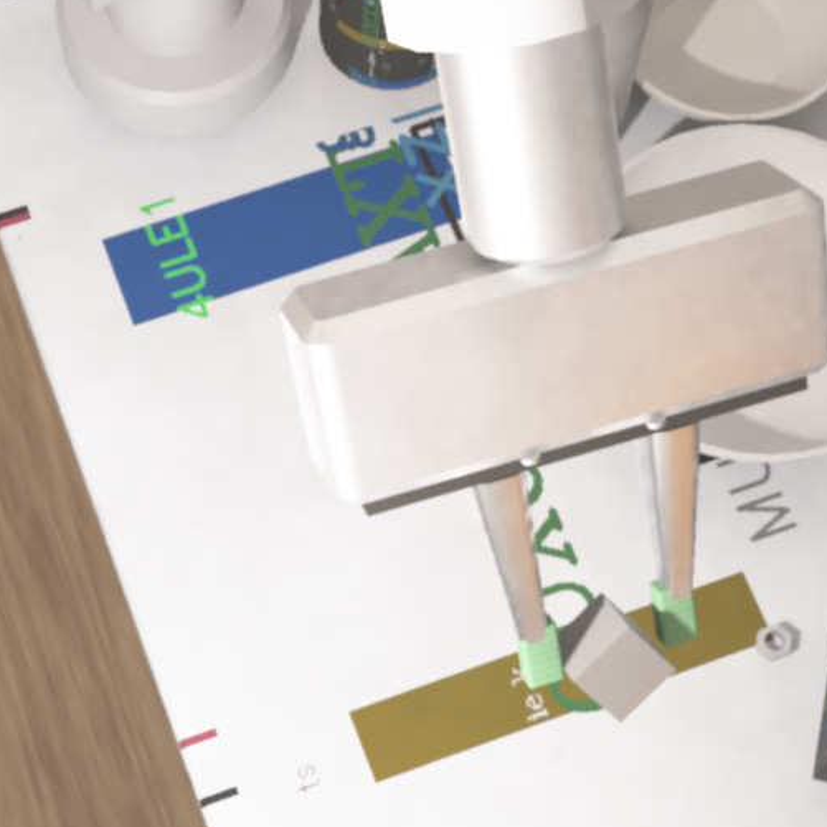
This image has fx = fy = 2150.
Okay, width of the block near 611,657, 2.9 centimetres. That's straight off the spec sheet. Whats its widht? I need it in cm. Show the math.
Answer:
True span = 2.9 cm (as stated)
No estimate is needed, so the answer is 2.9 cm.
